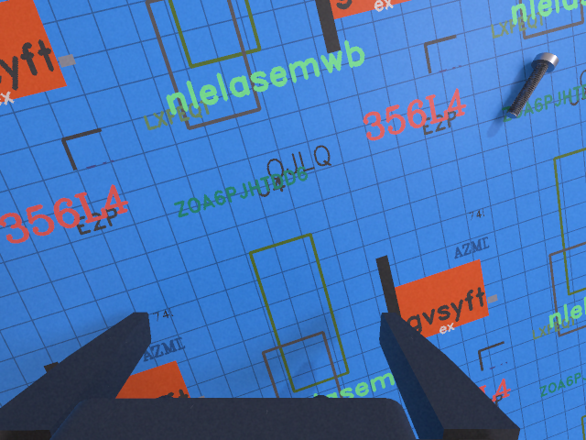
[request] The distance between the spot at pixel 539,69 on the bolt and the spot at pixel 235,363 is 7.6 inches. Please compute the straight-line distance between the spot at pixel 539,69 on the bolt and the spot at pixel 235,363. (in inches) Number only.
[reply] 7.6
